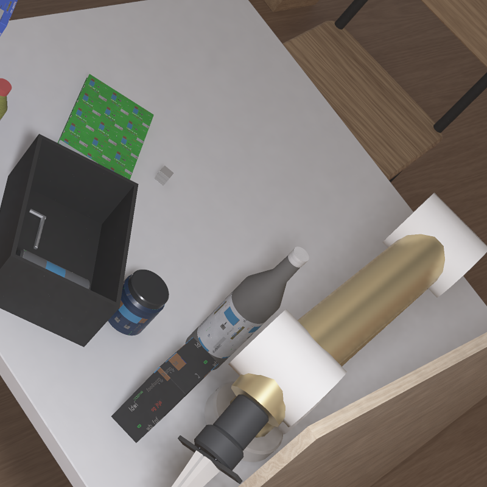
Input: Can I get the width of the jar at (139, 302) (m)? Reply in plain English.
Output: The width of the jar at (139, 302) is 0.07 m.
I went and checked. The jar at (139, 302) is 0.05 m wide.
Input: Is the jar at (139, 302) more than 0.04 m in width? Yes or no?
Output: Yes.
